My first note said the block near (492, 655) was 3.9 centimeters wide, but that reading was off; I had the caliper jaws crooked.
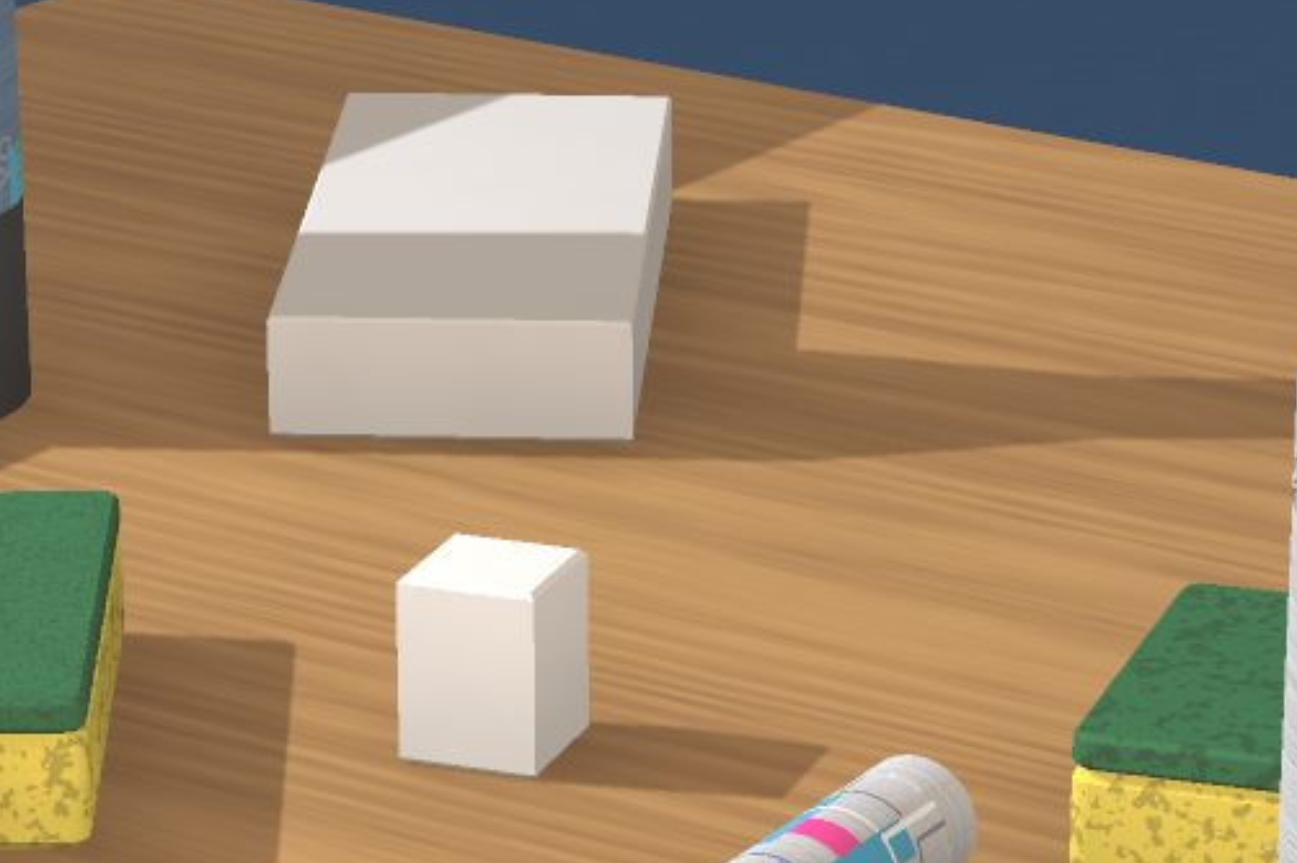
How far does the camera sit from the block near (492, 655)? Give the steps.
Physical size ~ 3.2 cm
Endpoints: (399, 656), (587, 656)
Apparent size = 587 - 399 = 188 px
Focal length ~ 6100 px
Distance = focal length * physical size / apparent size = 6100 * 3.2 / 188 = 103.8 cm
